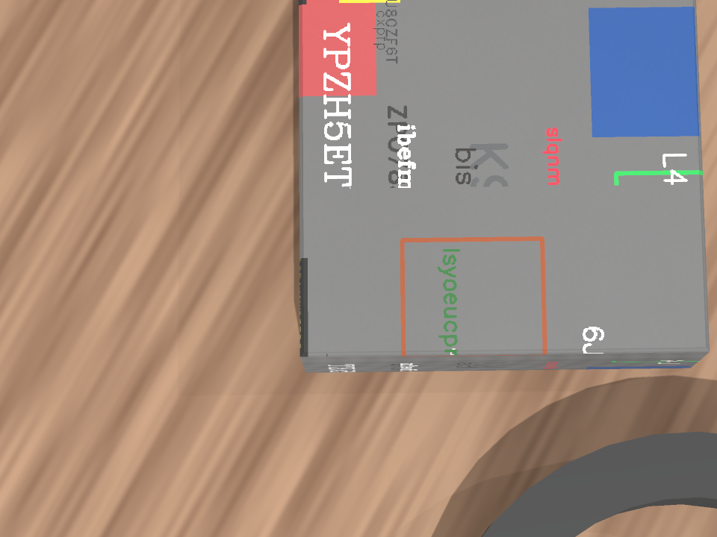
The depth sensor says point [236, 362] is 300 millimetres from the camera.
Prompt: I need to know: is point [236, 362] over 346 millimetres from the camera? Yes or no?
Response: no

